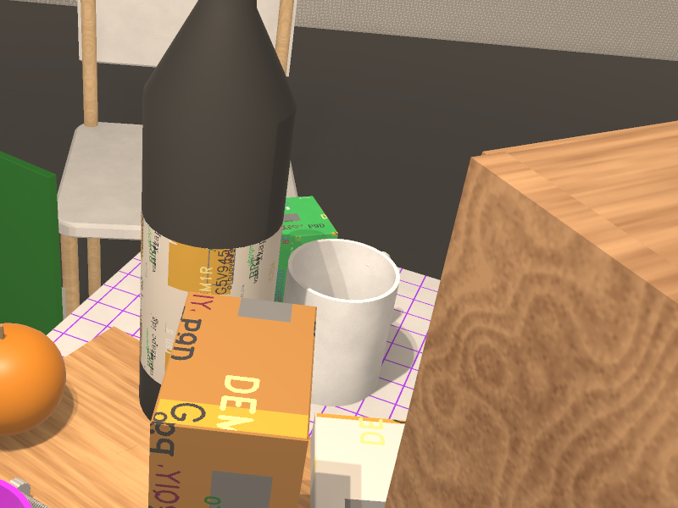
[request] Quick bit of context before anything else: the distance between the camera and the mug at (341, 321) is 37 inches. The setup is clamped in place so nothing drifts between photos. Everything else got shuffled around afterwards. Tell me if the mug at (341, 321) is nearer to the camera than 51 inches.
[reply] Yes
